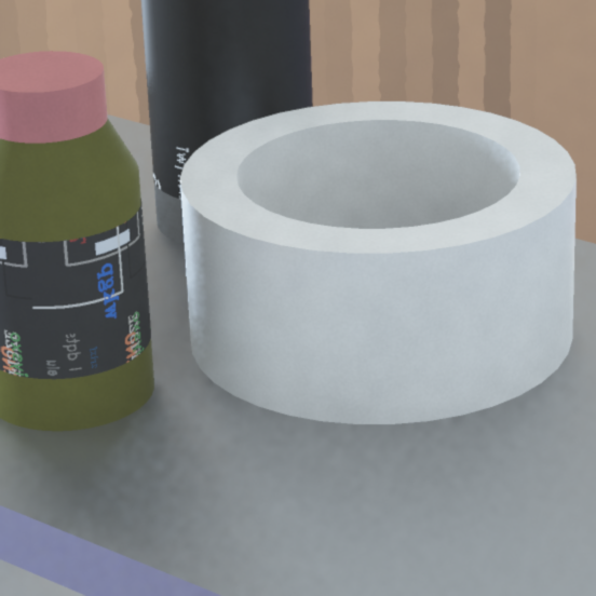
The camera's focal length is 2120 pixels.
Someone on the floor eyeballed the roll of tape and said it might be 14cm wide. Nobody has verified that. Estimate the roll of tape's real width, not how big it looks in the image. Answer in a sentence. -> It's about 10.2cm across.
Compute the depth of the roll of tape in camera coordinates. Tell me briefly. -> 52.5cm, roughly.
